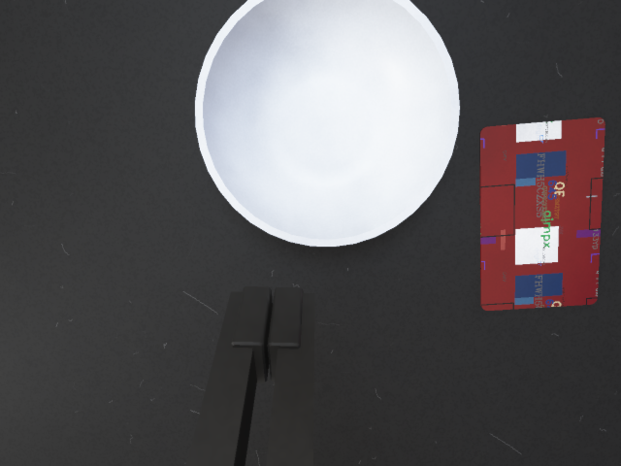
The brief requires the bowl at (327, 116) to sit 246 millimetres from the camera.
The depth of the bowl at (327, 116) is 164 millimetres.
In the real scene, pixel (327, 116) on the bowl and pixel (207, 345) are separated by 126 millimetres, point to point.
